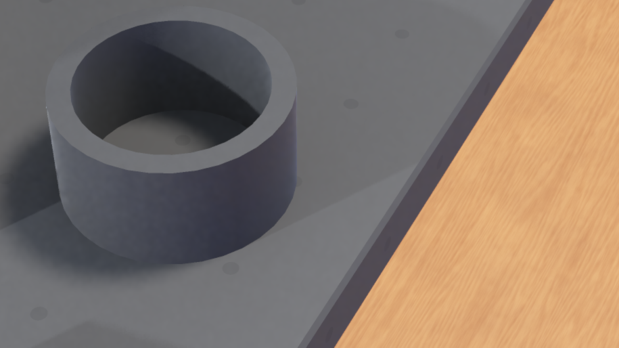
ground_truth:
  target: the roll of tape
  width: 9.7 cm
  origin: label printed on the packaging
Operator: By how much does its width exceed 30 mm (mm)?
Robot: 67
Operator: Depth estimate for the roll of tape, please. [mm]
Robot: 579
